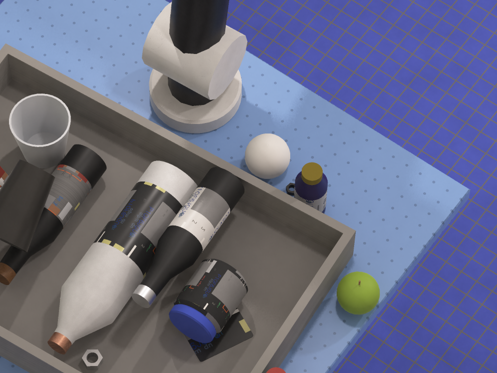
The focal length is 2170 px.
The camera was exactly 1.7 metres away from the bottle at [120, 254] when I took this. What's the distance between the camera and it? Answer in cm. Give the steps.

Distance ≈ 170.0 cm (from the question)
No estimate is needed, so the answer is 170.0 cm.
